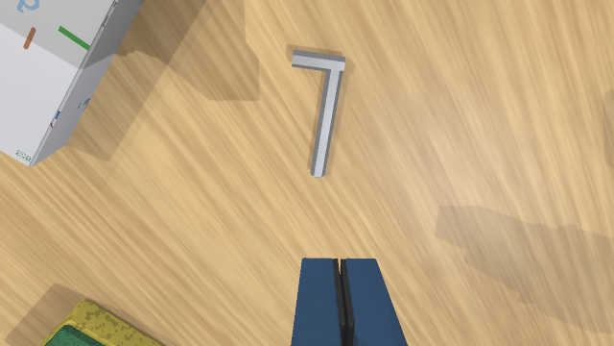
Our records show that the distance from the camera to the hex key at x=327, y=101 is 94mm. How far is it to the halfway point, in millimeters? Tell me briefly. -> That would be 47mm.
